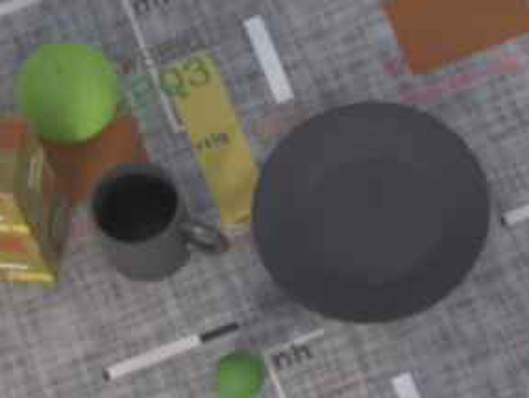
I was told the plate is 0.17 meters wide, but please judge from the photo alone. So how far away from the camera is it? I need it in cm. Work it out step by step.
Real size ≈ 18.9 cm
Opposite edges: (252, 212), (489, 212)
Apparent size = 489 - 252 = 237 px
Focal length ≈ 2740 px
Distance from the camera = focal length · real size / apparent size = 2740 · 18.9 / 237 = 218.5 cm
